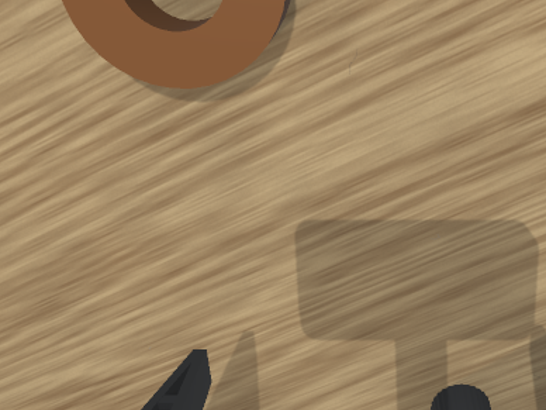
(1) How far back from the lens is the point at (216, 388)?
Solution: The point at (216, 388) is at a depth of 28 cm.
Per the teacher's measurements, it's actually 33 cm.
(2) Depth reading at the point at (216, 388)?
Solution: Along the camera's viewing axis, the point at (216, 388) is 33 cm out.
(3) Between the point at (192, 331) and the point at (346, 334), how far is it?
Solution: Between the point at (346, 334) and the point at (192, 331), the distance is 8 cm.
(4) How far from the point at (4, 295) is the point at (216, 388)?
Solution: The segment joining the point at (216, 388) and the point at (4, 295) has a length of 11 cm.
